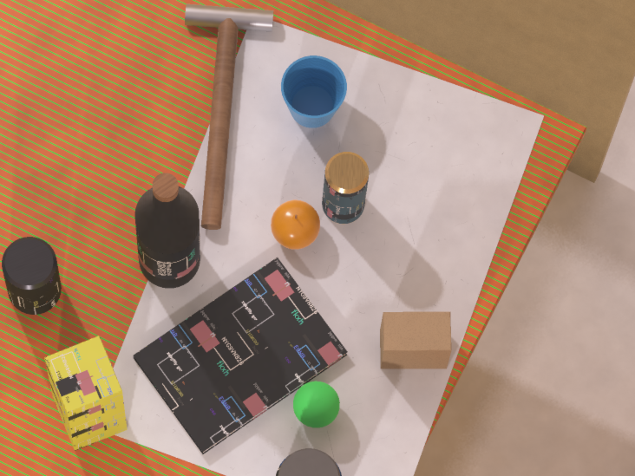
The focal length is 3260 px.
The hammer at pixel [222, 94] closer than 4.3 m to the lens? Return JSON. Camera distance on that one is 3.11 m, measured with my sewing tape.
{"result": true}

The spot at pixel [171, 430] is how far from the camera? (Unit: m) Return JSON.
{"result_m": 3.03}

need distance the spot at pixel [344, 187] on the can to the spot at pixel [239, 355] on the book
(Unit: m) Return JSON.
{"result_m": 0.19}

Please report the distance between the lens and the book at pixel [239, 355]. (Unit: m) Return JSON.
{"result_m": 3.05}

